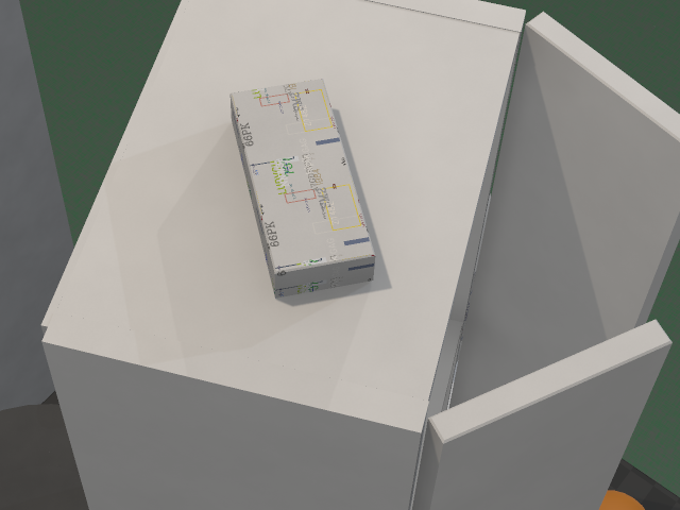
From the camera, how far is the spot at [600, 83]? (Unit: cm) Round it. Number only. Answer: 75
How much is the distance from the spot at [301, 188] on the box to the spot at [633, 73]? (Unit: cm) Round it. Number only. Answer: 202
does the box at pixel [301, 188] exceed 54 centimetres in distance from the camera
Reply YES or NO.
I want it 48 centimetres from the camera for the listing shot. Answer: YES
